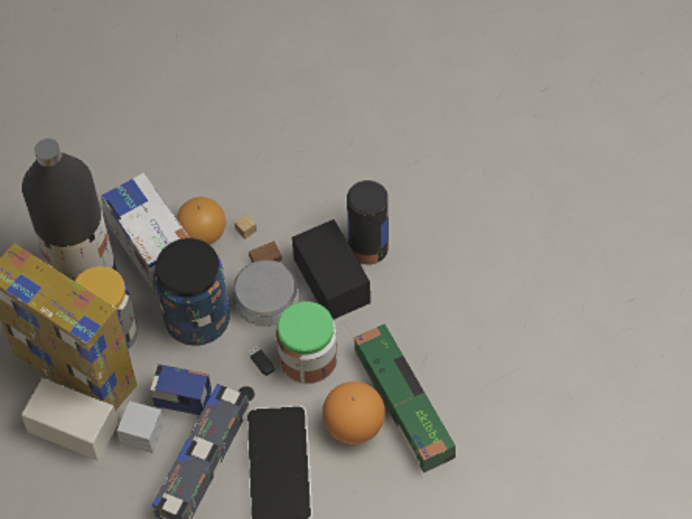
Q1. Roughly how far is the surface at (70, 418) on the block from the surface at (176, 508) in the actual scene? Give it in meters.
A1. 0.18

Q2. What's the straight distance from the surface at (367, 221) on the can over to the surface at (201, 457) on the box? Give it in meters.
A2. 0.37

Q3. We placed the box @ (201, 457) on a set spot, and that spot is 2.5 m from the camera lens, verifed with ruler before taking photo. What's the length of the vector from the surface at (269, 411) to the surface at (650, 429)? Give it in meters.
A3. 0.52

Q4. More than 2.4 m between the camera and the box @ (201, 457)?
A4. Yes

